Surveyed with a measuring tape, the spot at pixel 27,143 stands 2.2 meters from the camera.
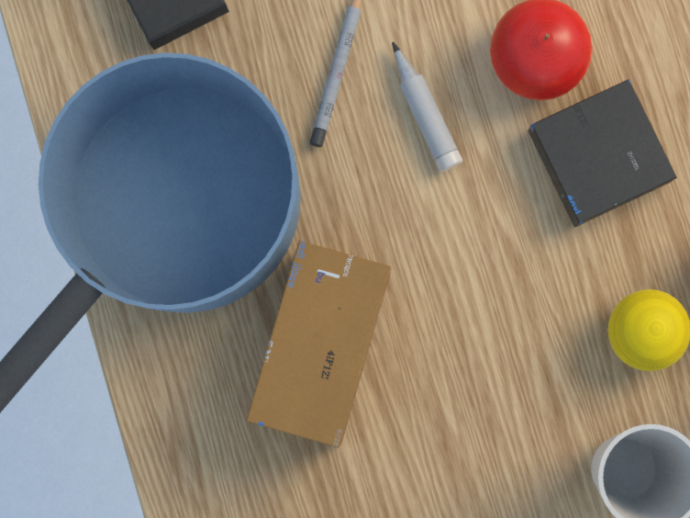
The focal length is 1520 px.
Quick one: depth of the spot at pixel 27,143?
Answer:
2.2 meters
